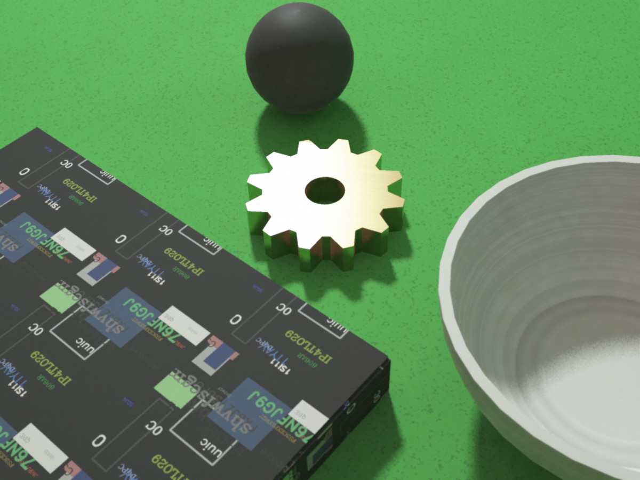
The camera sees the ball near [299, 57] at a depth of 30.9 cm.
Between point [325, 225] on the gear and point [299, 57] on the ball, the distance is 6.9 cm.
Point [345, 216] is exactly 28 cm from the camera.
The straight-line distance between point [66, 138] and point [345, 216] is 12.3 cm.
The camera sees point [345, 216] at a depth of 28 cm.
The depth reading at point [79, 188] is 28.5 cm.
